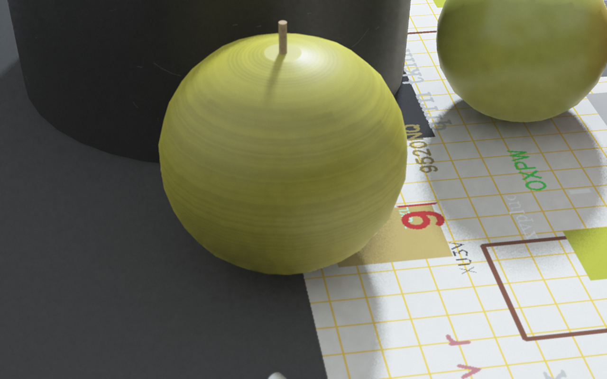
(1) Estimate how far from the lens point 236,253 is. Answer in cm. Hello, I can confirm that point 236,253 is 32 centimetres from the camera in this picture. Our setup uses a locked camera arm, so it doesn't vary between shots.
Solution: 32 cm
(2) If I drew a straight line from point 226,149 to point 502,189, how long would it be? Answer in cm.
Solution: about 12.6 cm
